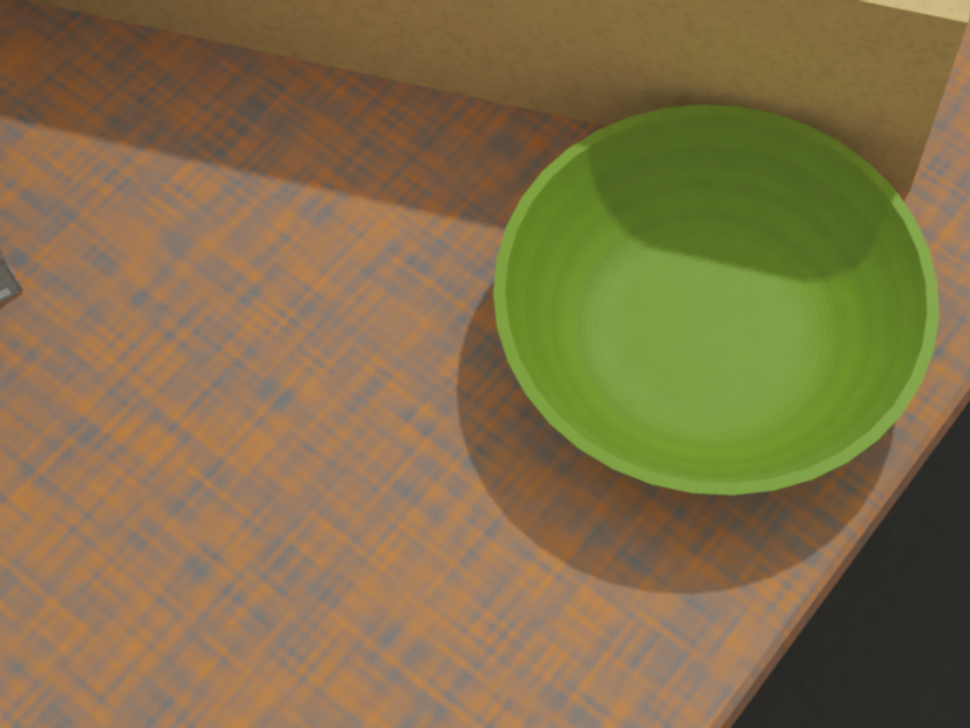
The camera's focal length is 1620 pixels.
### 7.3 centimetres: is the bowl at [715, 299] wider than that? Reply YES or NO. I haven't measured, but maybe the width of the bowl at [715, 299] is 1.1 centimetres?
YES

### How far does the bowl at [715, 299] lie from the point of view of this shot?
43.7 centimetres

